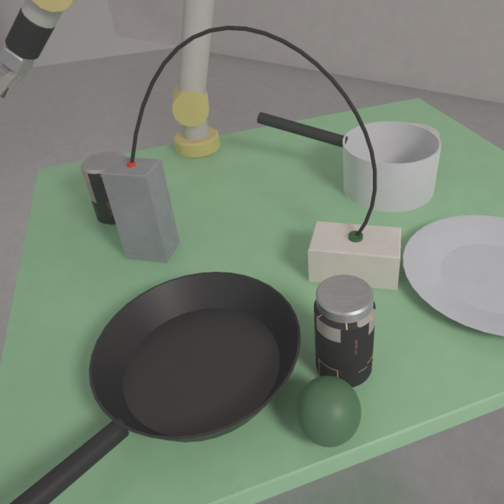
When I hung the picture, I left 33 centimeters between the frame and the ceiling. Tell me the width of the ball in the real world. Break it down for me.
Depth ≈ 48.1 cm
Edge pixels: (303, 387), (352, 436)
Span in the image = √((352 - 303)² + (436 - 387)²) = 69 px
Focal length ≈ 490 px
True span = depth × span in the image / focal length = 48.1 × 69 / 490 = 6.8 cm
